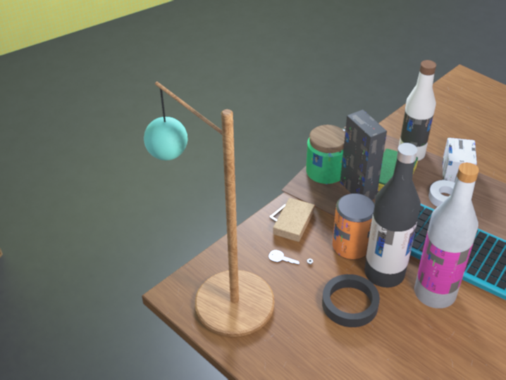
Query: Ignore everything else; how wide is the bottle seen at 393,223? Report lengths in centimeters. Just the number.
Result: 7.4
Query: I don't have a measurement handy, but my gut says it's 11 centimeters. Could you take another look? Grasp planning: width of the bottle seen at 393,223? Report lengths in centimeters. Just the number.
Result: 7.4
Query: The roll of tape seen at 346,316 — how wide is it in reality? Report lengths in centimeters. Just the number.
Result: 10.1
